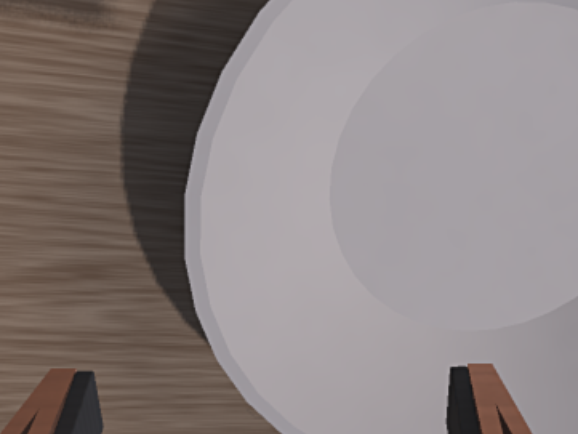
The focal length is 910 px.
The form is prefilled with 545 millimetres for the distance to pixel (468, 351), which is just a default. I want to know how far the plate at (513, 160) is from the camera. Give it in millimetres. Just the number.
200
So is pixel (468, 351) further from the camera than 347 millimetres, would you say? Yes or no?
no
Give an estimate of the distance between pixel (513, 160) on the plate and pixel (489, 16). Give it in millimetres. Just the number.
34
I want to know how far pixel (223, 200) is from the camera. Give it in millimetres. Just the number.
177
